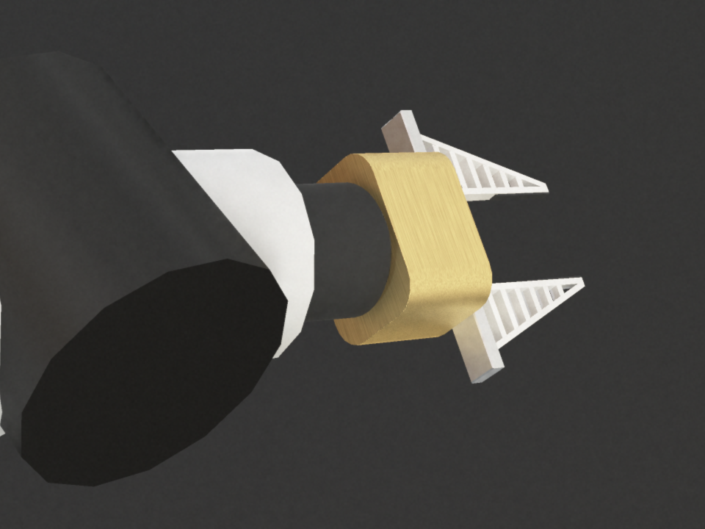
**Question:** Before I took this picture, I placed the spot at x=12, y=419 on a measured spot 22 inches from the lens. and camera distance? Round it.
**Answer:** 22 inches

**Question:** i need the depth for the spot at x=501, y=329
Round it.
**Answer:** 27 inches

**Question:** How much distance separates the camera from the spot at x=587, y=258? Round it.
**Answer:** 70 inches

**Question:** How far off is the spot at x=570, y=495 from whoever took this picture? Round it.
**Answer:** 64 inches

